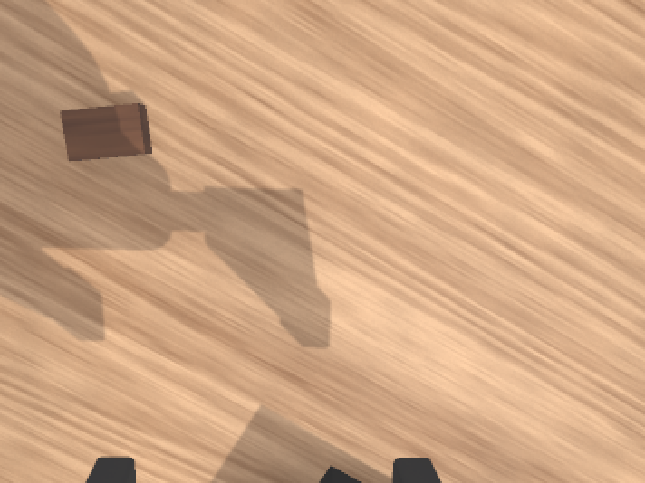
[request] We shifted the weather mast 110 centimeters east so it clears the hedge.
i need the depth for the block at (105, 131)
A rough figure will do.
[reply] 20 centimeters
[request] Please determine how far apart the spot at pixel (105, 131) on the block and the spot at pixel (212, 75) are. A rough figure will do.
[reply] 4 centimeters
